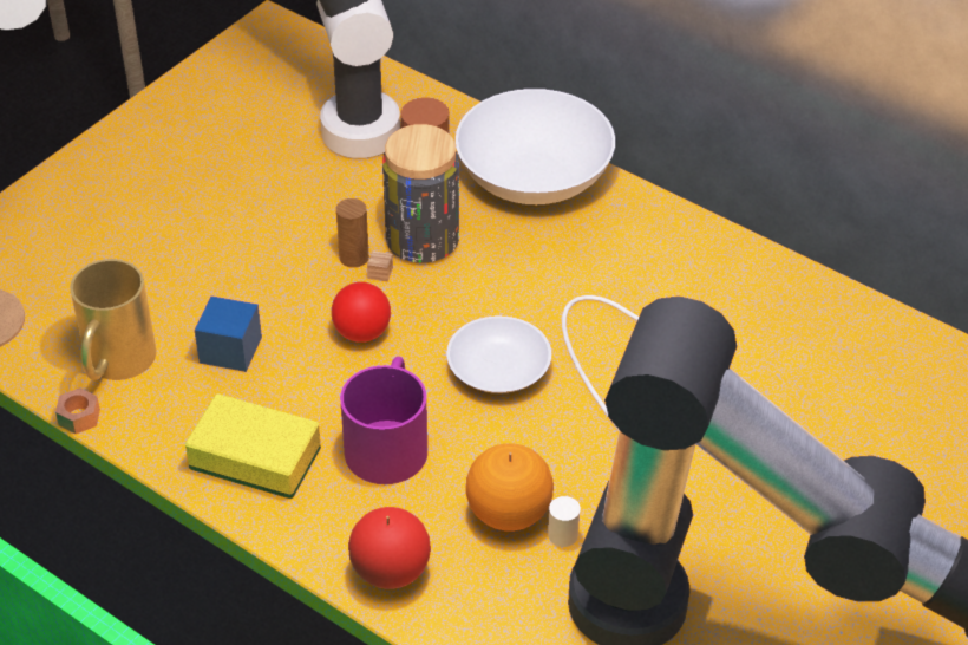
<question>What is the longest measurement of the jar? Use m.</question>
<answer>0.15</answer>
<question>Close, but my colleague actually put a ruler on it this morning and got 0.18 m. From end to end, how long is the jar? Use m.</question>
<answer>0.18</answer>
